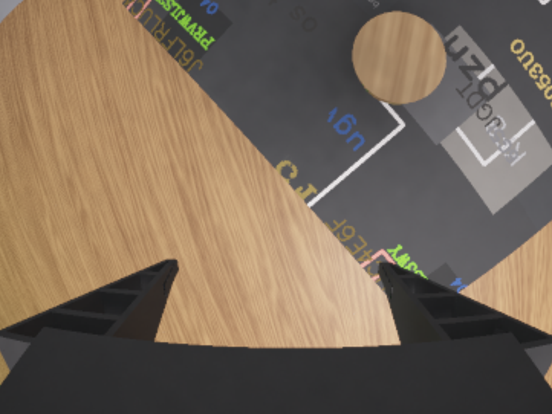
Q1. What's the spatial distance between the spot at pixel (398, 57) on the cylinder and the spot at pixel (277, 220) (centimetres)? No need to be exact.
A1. 12 cm

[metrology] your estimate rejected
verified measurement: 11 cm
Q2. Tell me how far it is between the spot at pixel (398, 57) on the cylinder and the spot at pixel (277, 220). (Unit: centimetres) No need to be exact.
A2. 11 cm

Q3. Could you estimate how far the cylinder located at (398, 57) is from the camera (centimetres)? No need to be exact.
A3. 13 cm

